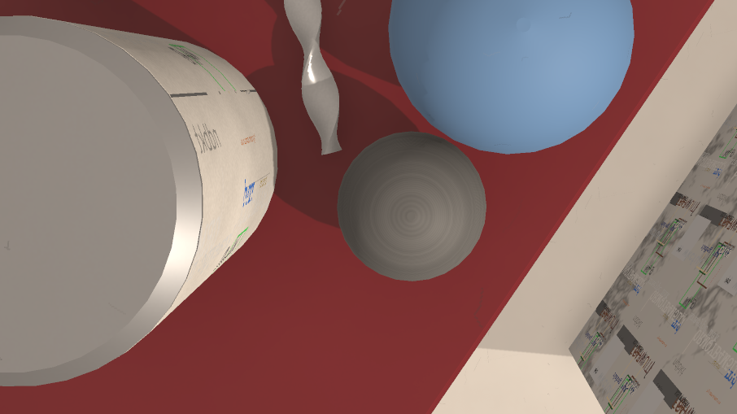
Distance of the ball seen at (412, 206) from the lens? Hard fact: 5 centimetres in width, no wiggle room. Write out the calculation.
Physical size = 5.0 cm, as given
Endpoints: (359, 259), (464, 153)
Size in the image = √((464 - 359)² + (259 - 153)²) = 149 px
Focal length ≈ 950 px
Distance from the camera = focal length × physical size / size in the image = 950 × 5.0 / 149 = 31.9 cm
